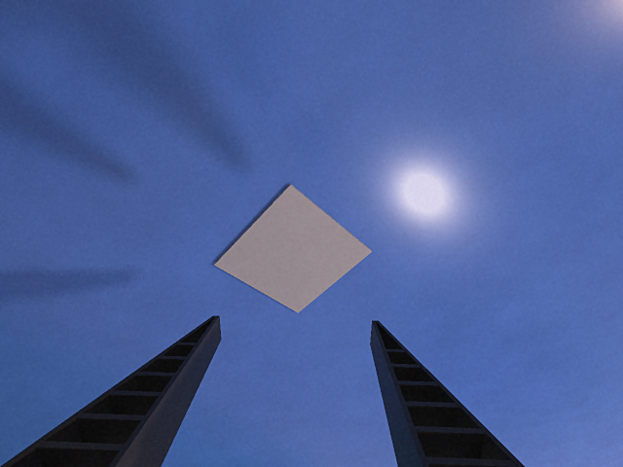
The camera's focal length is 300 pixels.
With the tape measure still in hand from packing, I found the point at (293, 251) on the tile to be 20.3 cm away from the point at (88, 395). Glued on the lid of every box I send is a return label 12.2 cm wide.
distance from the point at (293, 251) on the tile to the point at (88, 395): 20.3 cm.
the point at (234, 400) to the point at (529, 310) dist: 25.1 cm.
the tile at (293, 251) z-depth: 17.4 cm.
